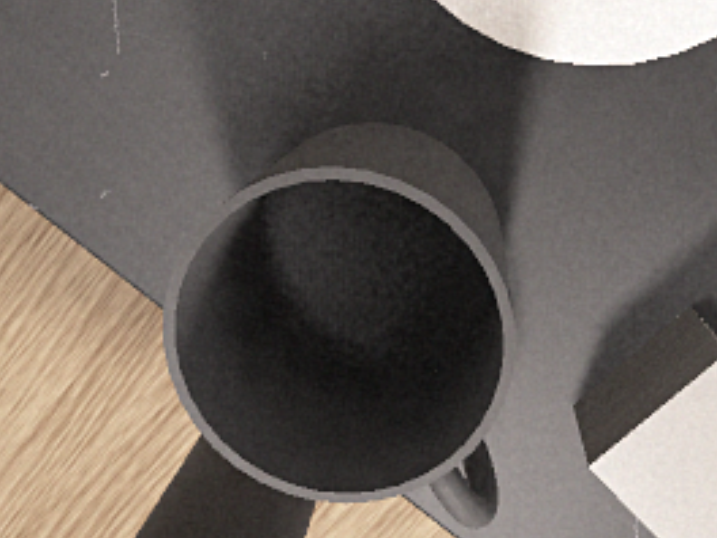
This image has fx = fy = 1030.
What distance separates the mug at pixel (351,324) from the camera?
~0.377 meters
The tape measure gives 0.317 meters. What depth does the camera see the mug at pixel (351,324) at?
0.317 meters
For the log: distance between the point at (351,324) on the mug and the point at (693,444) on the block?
~0.109 meters
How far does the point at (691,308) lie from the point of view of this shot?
~0.306 meters
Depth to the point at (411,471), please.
~0.237 meters
